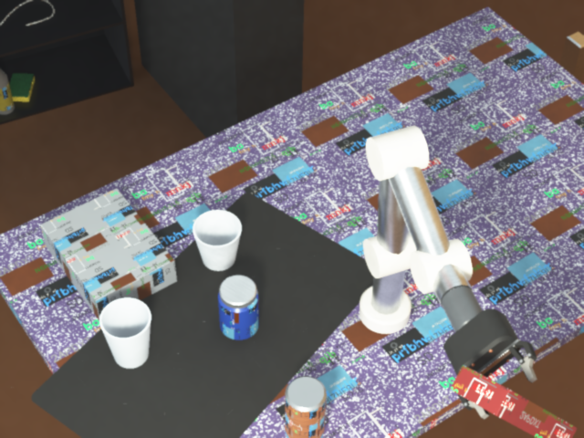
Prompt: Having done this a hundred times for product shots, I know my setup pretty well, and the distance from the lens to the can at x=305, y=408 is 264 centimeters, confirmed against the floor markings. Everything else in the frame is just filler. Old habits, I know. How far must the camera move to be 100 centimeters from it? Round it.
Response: It works out to 164 centimeters.

